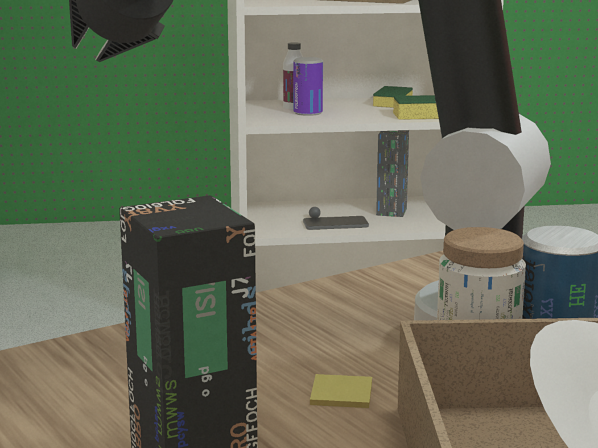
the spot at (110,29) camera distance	98.7 cm
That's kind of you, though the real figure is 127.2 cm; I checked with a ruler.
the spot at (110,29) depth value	127.2 cm
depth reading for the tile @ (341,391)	114.4 cm
